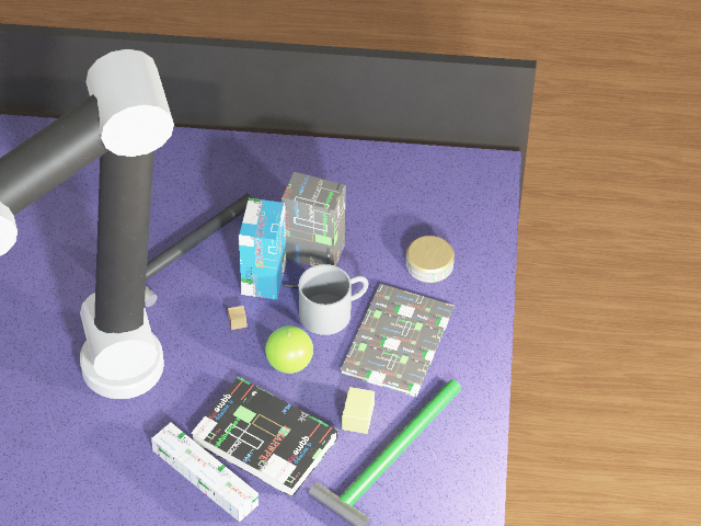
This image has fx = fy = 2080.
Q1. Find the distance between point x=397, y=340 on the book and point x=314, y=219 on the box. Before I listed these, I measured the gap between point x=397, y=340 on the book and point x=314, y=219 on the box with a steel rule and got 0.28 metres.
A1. 0.28 metres

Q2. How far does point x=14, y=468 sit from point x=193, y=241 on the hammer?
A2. 0.6 metres

